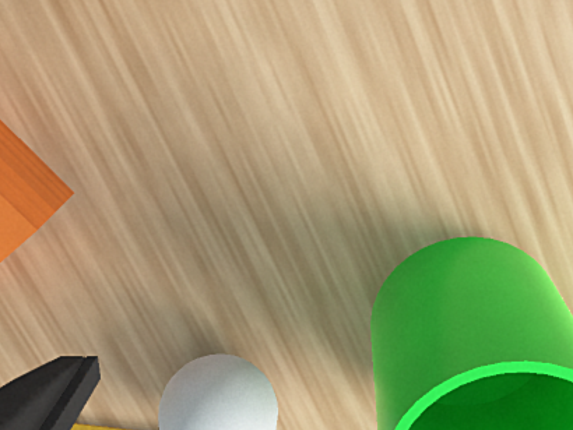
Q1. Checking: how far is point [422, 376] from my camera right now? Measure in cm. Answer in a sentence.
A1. Seen from the camera, point [422, 376] lies at a depth of 20 centimeters.

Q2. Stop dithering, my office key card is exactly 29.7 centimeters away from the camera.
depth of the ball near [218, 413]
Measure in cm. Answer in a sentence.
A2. The ball near [218, 413] sits 25.2 centimeters from the camera.

